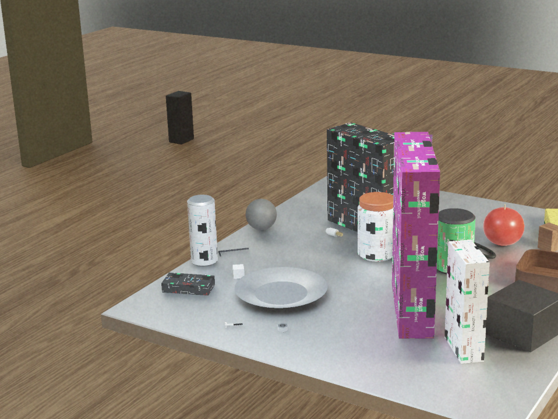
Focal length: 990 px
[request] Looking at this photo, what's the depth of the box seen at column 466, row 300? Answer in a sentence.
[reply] The distance between the lens and the box seen at column 466, row 300 is 1.53 meters.
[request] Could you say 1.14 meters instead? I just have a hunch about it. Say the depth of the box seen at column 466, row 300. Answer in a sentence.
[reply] The box seen at column 466, row 300 sits 1.53 meters from the camera.
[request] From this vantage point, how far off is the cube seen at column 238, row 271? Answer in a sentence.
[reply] The camera is separated from the cube seen at column 238, row 271 by 1.88 meters.
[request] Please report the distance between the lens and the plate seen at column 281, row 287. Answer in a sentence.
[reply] The depth of the plate seen at column 281, row 287 is 1.83 meters.
